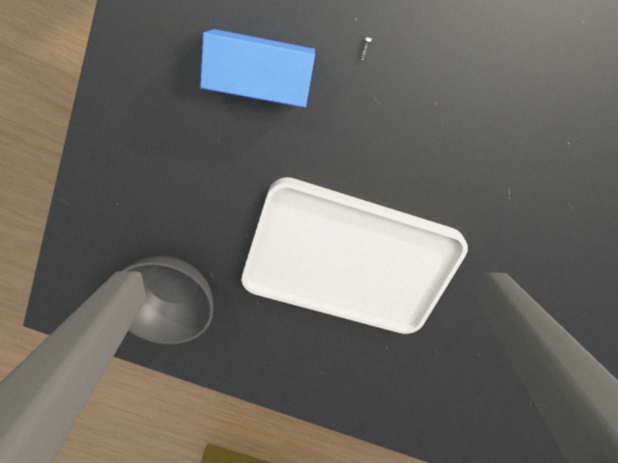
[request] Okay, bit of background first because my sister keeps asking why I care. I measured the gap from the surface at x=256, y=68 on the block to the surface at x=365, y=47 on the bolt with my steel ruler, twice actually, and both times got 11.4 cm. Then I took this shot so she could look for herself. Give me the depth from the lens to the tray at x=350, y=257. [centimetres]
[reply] 53.5 cm
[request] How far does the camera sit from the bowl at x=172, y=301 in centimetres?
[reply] 56.9 cm
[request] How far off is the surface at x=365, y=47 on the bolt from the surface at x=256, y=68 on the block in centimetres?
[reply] 11.4 cm
